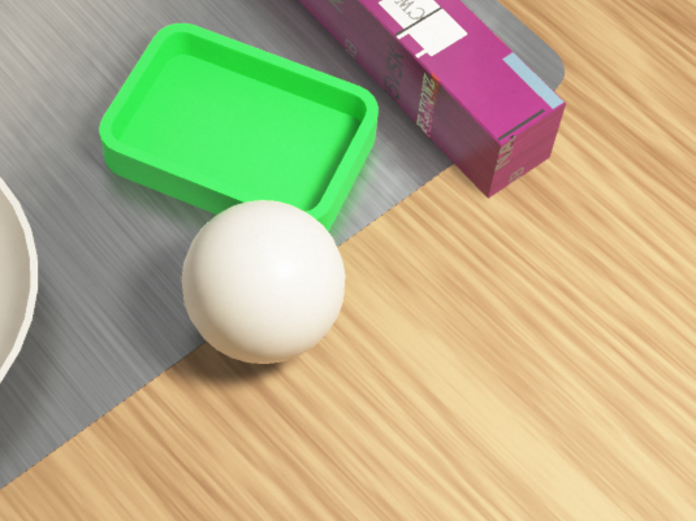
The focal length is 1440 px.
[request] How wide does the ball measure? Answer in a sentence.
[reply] For the ball, the width is 6.4 cm.
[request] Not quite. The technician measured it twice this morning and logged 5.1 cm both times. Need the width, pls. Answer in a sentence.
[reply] The width across the ball works out to 5.1 cm.
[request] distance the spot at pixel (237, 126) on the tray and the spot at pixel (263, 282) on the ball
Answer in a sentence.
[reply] The vector from the spot at pixel (237, 126) on the tray to the spot at pixel (263, 282) on the ball has a length of 10.3 cm.
